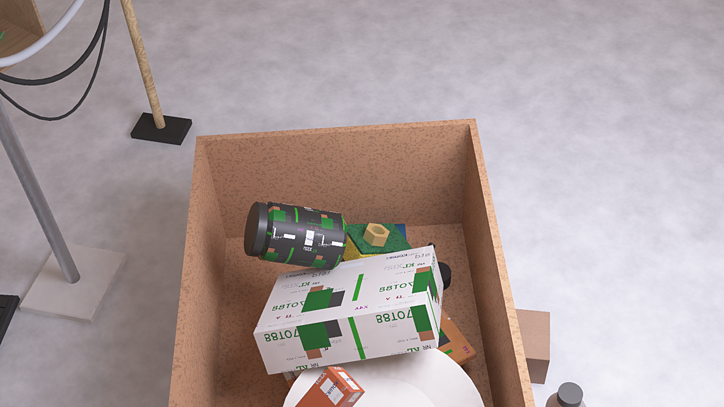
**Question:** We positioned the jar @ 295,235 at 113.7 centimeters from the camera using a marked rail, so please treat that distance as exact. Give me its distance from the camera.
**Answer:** That's given as 113.7 centimeters.

